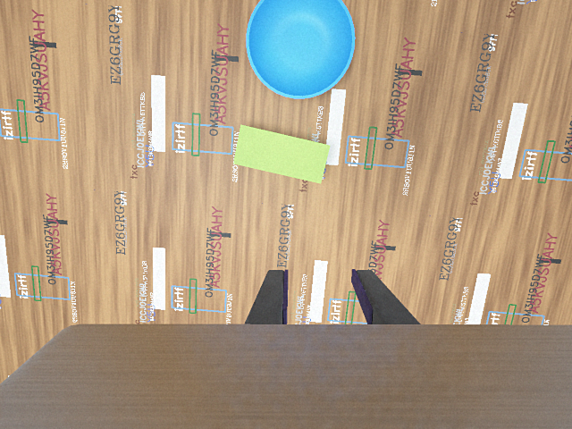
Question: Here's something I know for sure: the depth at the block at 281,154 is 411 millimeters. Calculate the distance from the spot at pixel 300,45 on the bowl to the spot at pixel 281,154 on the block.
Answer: 132 millimeters

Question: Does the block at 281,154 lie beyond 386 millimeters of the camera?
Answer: yes

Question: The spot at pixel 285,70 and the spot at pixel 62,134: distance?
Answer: 297 millimeters

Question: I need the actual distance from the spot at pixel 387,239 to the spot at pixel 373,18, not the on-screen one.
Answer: 273 millimeters

